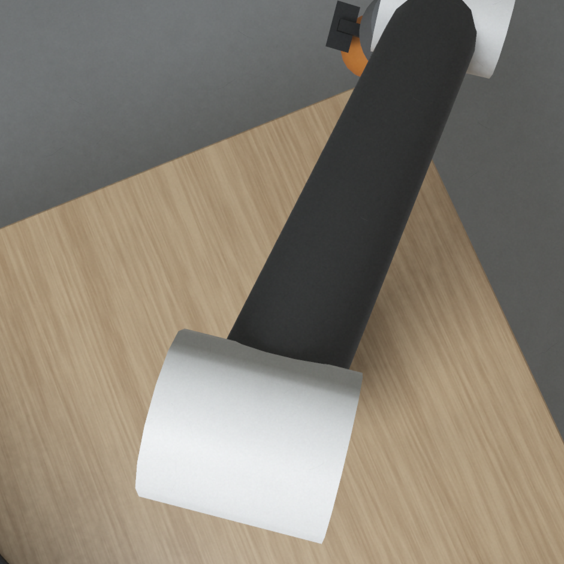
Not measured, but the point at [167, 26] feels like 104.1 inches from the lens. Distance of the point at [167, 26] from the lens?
79.1 inches
